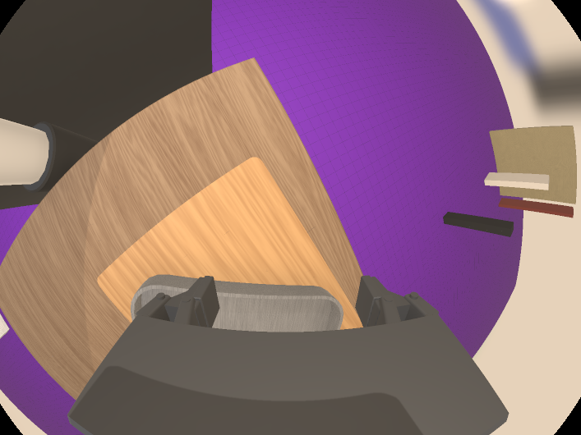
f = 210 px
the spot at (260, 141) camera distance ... 22.4 centimetres
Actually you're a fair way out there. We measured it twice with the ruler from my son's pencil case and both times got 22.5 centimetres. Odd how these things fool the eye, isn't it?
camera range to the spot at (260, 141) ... 22.5 centimetres
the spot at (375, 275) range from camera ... 113.4 centimetres
